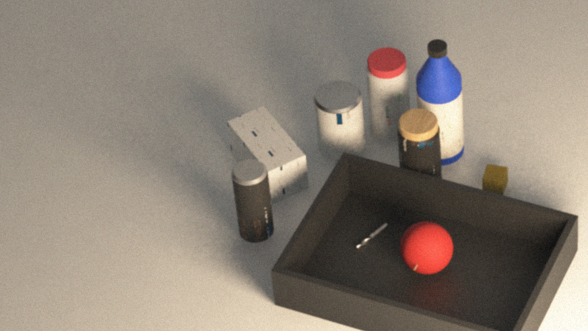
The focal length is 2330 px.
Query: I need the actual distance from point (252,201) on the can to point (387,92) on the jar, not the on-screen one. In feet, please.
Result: The Euclidean distance from point (252,201) on the can to point (387,92) on the jar measures 0.9 feet.
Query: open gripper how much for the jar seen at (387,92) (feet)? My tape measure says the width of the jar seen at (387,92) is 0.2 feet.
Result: The jar seen at (387,92) has a width of 0.2 feet.
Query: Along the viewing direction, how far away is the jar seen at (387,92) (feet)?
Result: The jar seen at (387,92) has a depth from the camera of 11.3 feet.
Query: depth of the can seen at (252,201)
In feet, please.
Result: The camera sees the can seen at (252,201) at a depth of 10.9 feet.
